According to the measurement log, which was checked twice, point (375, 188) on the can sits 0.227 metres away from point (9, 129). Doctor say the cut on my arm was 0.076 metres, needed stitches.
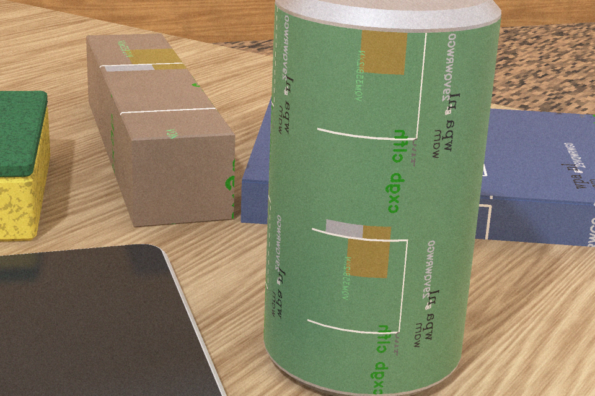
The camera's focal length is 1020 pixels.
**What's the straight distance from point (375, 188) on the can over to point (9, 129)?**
0.227 metres

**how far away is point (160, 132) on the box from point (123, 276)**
approximately 0.084 metres

